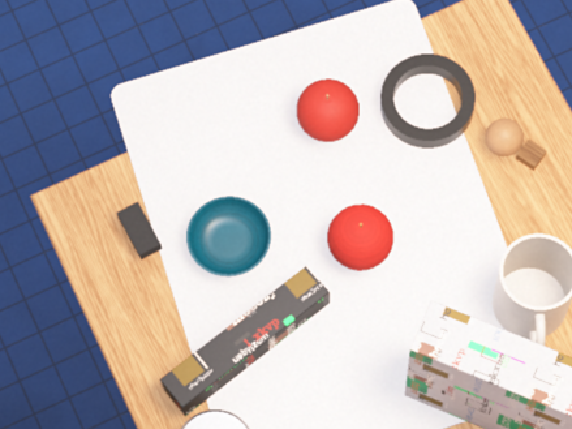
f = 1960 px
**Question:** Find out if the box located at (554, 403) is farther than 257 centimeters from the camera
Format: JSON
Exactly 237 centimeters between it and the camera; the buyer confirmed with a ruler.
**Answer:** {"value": false}

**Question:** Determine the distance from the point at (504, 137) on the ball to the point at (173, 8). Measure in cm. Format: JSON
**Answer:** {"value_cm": 128}

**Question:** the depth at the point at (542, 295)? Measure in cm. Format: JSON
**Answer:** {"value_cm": 265}

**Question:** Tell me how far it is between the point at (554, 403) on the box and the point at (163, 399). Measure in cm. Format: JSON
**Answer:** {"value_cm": 56}

